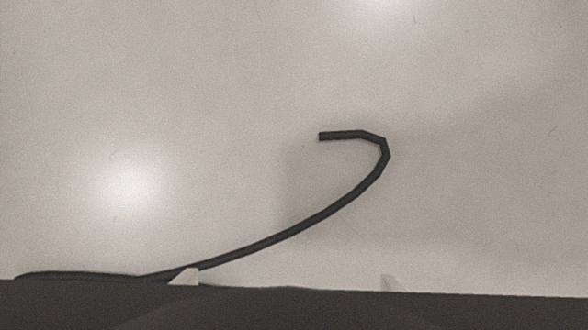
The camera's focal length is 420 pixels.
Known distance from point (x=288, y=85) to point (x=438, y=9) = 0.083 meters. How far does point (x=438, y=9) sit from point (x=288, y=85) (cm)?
8.3 cm
